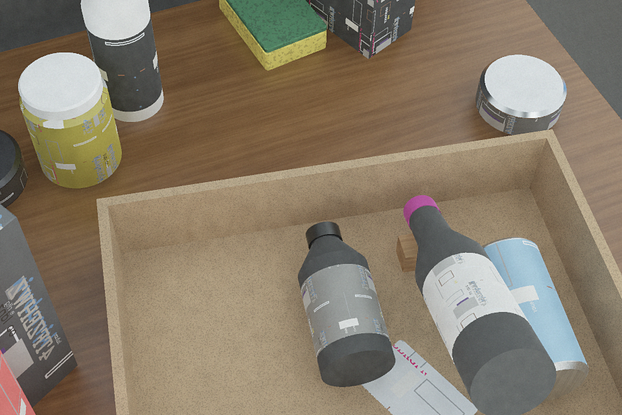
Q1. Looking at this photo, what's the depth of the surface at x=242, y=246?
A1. 82.5 cm

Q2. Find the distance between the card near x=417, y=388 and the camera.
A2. 74.8 cm

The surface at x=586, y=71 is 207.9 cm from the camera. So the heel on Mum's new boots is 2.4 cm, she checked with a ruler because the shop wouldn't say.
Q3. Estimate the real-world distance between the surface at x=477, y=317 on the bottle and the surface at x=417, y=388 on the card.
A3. 13.5 cm

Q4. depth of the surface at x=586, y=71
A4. 207.9 cm

